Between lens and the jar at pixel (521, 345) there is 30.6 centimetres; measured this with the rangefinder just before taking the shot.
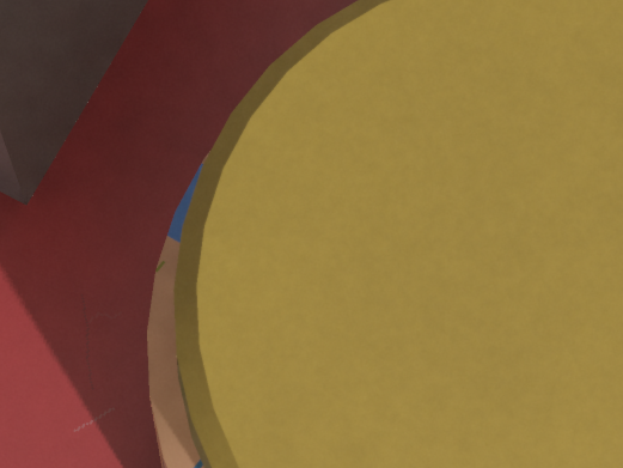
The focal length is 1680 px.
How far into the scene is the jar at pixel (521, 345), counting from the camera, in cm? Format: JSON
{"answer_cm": 30.6}
